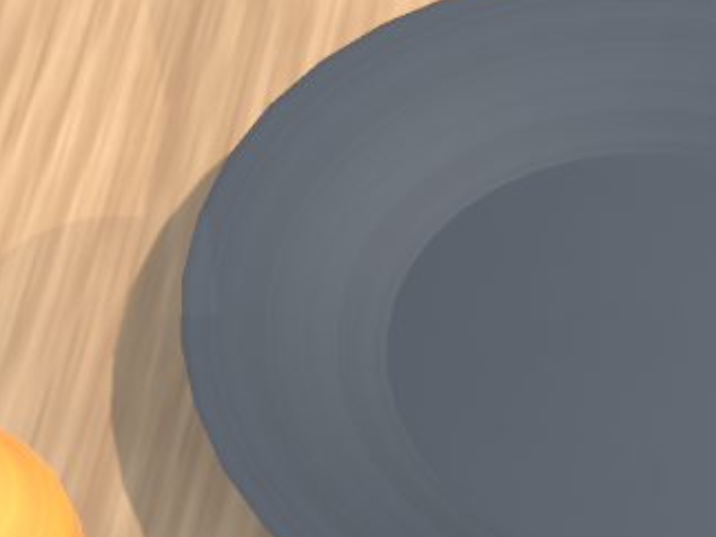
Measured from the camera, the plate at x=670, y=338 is 1.098 metres away.
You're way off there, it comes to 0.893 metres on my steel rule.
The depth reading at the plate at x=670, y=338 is 0.893 metres.
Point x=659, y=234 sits 0.914 metres from the camera.
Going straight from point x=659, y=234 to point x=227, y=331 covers 0.107 metres.
